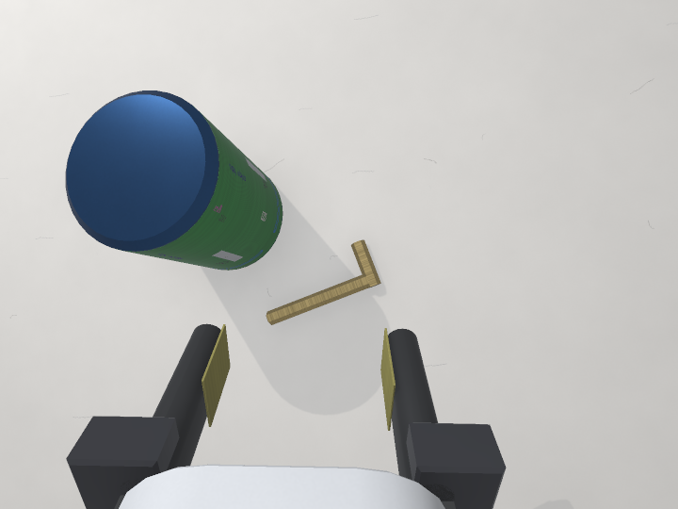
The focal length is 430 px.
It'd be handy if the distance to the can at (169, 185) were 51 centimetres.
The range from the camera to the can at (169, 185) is 18.4 centimetres.
